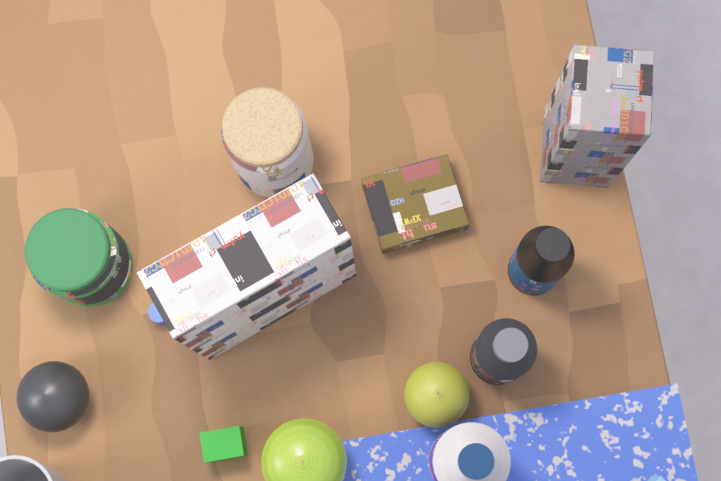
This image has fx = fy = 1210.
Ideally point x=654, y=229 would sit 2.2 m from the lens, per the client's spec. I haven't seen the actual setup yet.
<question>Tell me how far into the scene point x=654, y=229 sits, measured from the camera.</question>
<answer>About 2.054 m</answer>
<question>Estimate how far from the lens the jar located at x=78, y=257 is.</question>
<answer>About 1.1 m</answer>
